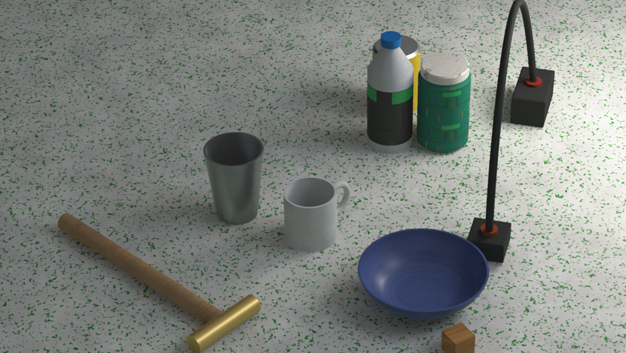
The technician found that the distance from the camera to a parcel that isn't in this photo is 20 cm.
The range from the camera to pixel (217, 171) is 217 cm.
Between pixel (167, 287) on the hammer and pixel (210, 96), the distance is 50 cm.
